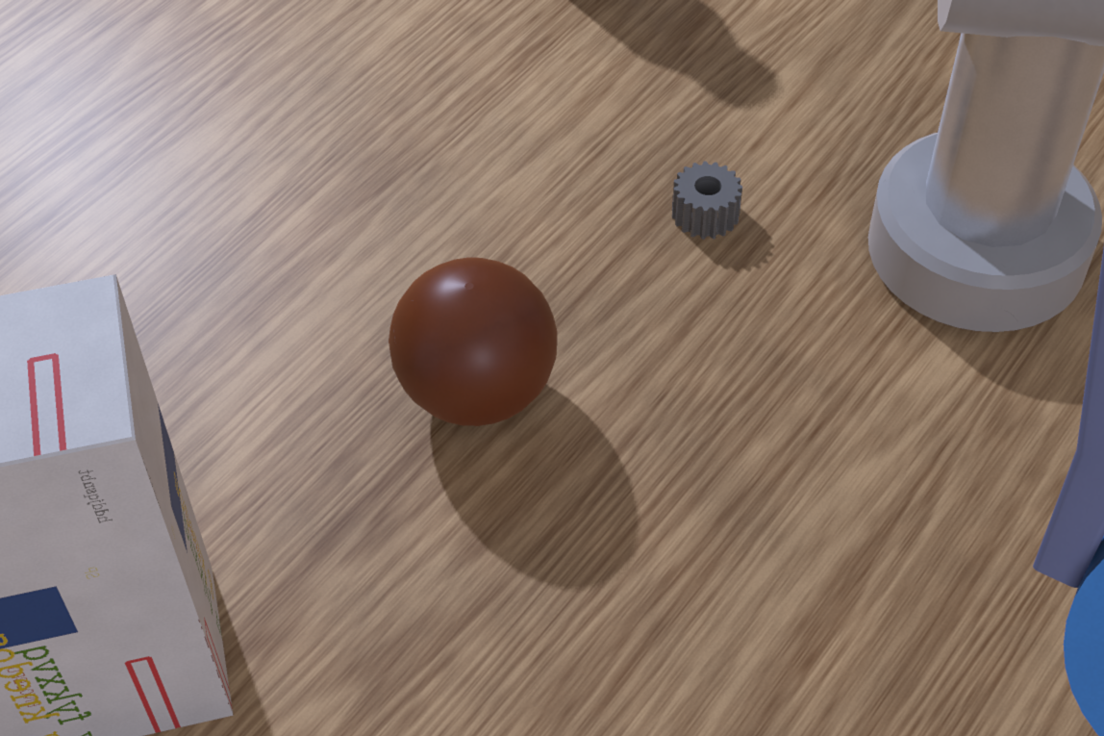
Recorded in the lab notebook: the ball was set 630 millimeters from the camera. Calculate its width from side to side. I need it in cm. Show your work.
Distance ≈ 63.0 cm (from the question)
Edges: (388, 342), (556, 342)
Size in the image = 556 - 388 = 168 px
Focal length ≈ 1670 px
Actual size = distance · size in the image / focal length = 63.0 · 168 / 1670 = 6.3 cm
